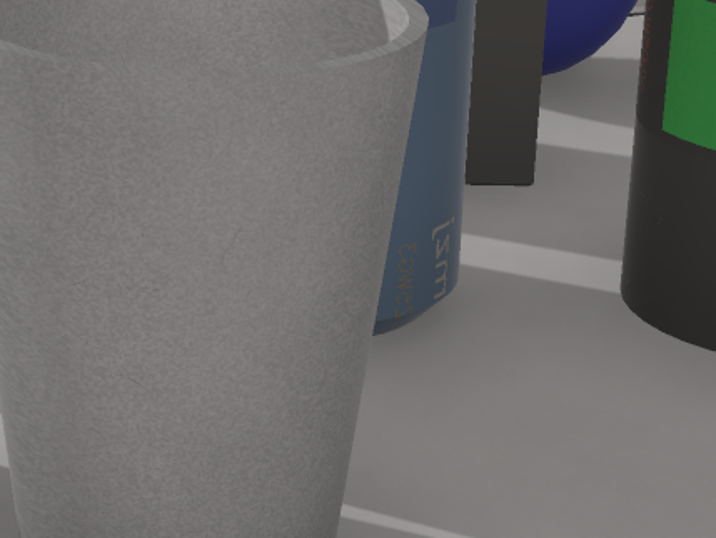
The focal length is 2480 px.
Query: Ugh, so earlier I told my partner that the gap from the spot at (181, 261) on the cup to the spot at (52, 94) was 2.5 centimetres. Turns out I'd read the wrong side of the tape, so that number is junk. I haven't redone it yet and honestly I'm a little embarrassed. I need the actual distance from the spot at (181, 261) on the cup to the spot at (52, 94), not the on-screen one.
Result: 3 centimetres
